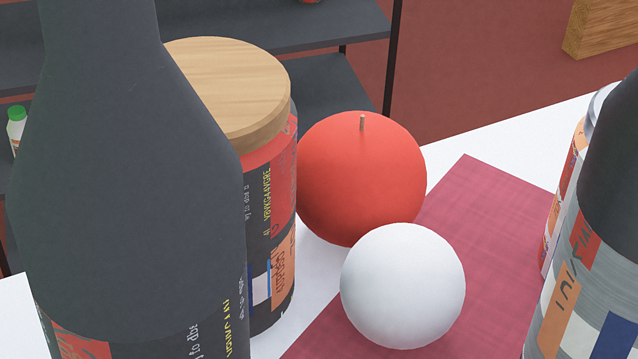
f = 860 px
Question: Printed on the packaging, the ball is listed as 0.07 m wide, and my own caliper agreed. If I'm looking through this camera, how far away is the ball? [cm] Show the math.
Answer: True size ≈ 7.0 cm (your figure)
Edge pixels: (358, 241), (447, 331)
Size in pixels = √((447 - 358)² + (331 - 241)²) = 127 px
Distance from the camera = focal length × true size / size in pixels = 860 × 7.0 / 127 = 47.4 cm
